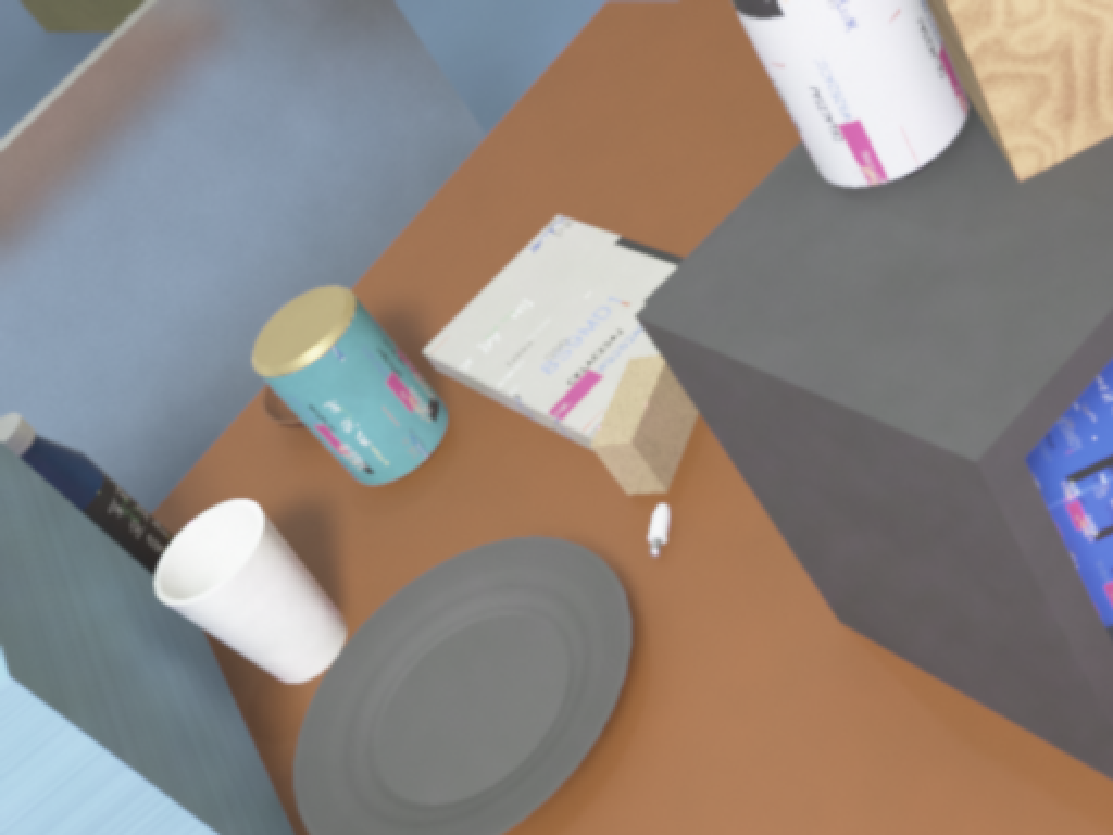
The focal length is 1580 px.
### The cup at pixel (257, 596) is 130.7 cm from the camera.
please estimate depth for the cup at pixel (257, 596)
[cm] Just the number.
130.7

